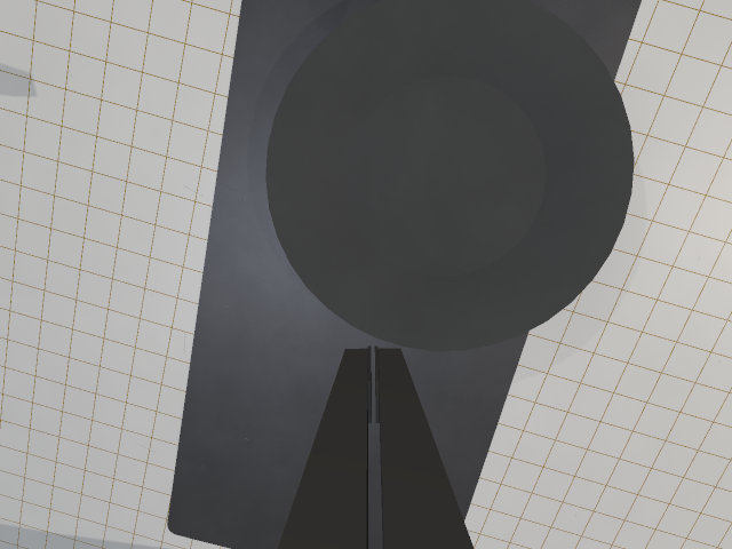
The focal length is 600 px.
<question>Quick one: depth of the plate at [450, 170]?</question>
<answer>33.8 cm.</answer>
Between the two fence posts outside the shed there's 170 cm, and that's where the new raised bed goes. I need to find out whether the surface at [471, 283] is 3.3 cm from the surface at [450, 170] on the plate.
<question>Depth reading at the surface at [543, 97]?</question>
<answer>31.7 cm.</answer>
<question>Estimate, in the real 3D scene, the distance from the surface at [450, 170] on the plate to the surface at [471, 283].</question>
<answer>6.8 cm.</answer>
